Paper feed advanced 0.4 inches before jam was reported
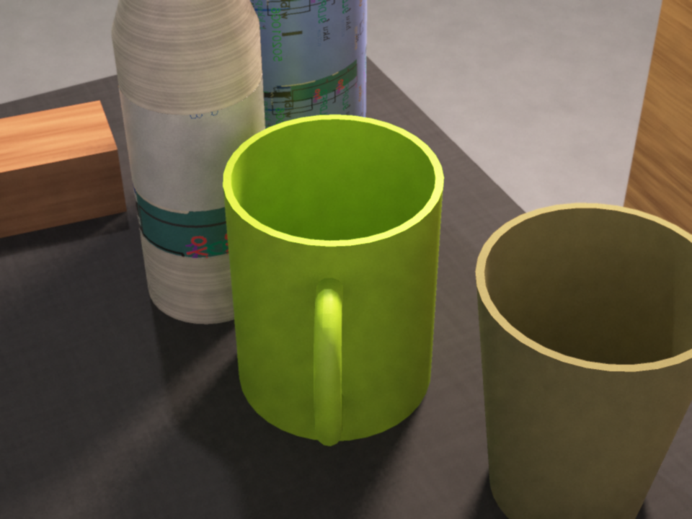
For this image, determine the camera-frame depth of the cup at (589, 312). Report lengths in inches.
About 18.3 inches.
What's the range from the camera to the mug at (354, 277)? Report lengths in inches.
About 17.3 inches.
